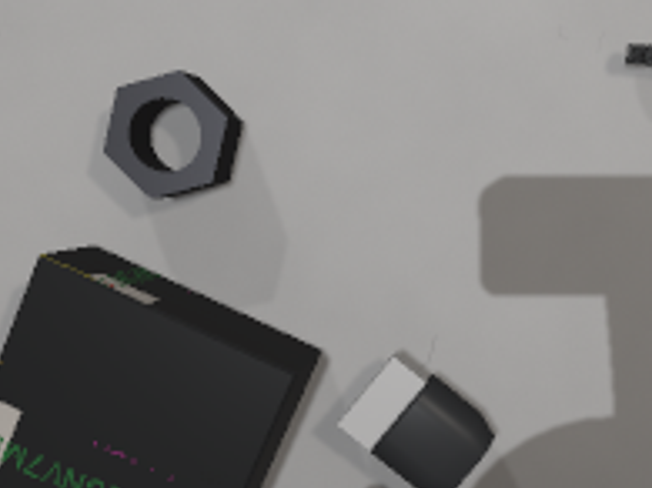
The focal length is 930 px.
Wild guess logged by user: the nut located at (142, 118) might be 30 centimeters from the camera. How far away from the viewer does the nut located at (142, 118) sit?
22.5 centimeters.
